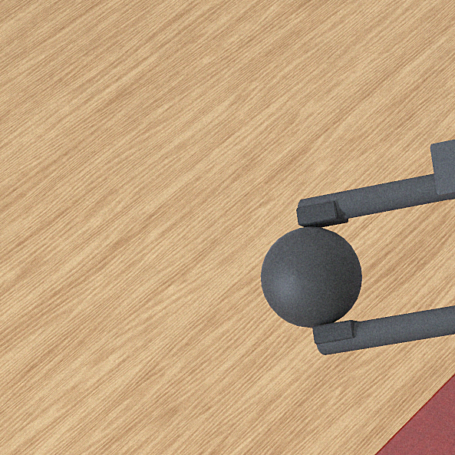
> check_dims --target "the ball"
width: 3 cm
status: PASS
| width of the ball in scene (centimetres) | 3 |
